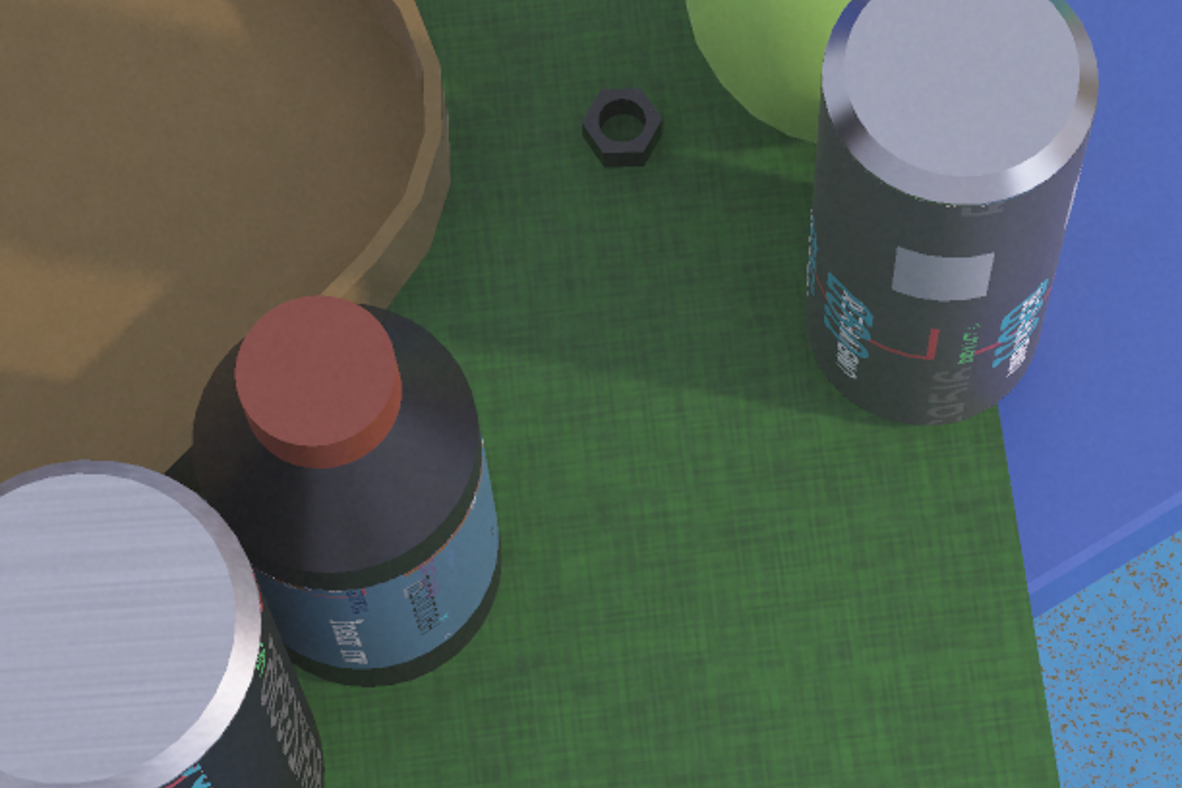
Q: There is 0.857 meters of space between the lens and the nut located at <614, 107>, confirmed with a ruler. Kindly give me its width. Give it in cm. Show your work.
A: Depth ≈ 85.7 cm (your figure)
Edge pixels: (582, 130), (662, 125)
Span in the image = √((662 - 582)² + (130 - 125)²) = 80 px
Focal length ≈ 3450 px
True span = depth × span in the image / focal length = 85.7 × 80 / 3450 = 2.0 cm
